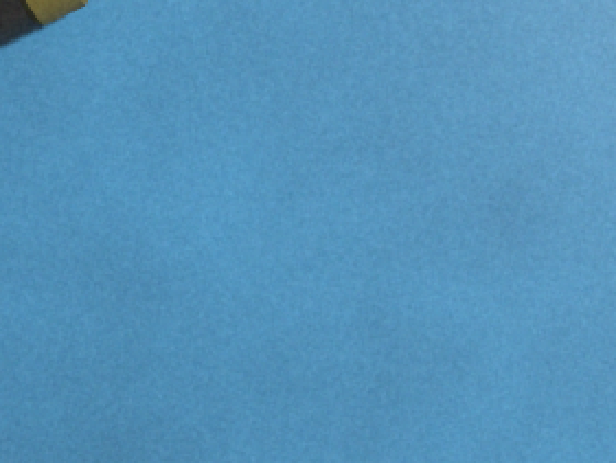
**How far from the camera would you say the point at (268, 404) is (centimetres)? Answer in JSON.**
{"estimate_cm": 17.2}

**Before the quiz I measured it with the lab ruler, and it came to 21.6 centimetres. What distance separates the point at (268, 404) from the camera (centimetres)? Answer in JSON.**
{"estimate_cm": 21.6}

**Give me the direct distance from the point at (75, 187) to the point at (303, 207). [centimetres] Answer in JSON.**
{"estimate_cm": 5}

